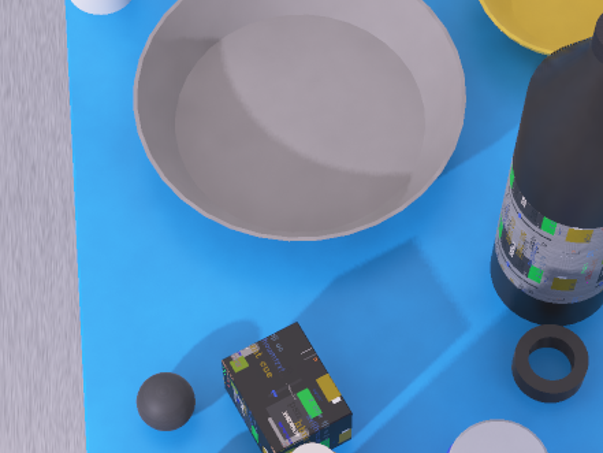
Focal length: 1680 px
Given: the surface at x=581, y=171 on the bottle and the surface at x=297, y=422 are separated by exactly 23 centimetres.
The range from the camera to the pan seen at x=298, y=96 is 112.4 centimetres.
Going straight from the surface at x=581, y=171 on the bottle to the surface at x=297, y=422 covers 23 centimetres.
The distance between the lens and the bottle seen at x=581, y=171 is 87.2 centimetres.
